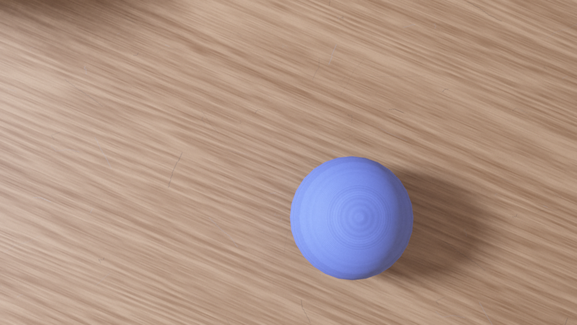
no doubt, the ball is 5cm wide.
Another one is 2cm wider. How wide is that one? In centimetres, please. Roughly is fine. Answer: 7
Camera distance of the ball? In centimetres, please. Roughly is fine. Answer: 22
